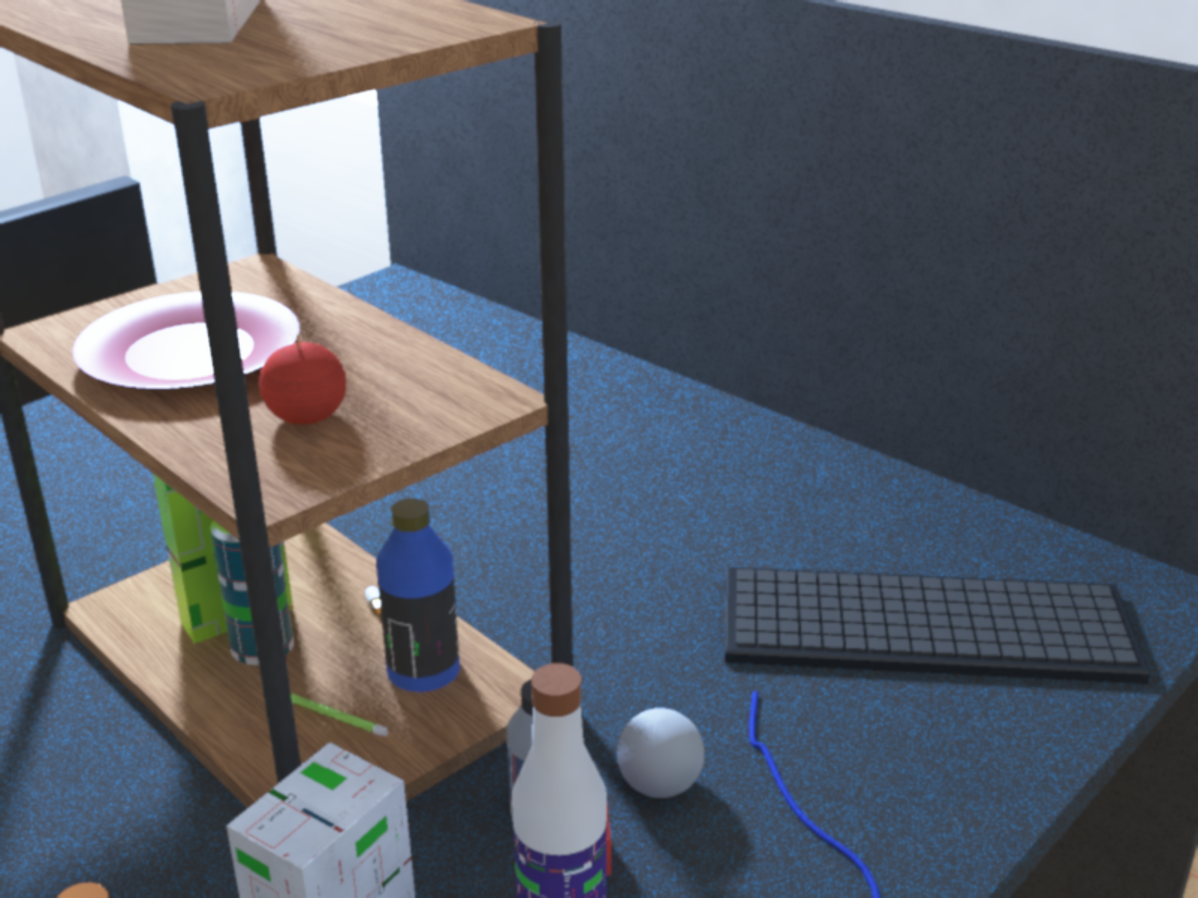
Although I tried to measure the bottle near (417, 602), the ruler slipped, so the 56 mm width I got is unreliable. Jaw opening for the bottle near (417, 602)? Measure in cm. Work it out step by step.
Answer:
Distance from the camera ≈ 115.1 cm
Endpoints: (380, 597), (454, 592)
Size in the image = √((454 − 380)² + (597 − 592)²) = 74 px
Focal length ≈ 1430 px
True size = distance from the camera × size in the image ÷ focal length = 115.1 × 74 ÷ 1430 = 6.0 cm
